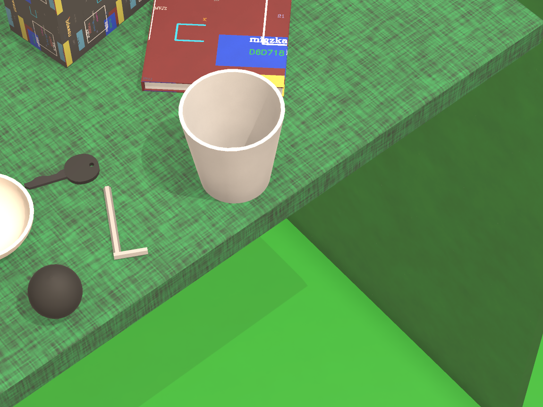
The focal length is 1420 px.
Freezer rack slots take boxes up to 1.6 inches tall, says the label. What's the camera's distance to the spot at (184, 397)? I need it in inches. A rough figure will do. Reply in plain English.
The distance between the lens and the spot at (184, 397) is 79 inches.
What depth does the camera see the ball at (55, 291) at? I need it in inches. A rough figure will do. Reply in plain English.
Measured from the camera, the ball at (55, 291) is 40 inches away.
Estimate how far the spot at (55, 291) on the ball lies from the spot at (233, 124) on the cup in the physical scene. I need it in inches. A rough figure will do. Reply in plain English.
Taking depth into account, the spot at (233, 124) on the cup and the spot at (55, 291) on the ball are 8 inches apart.
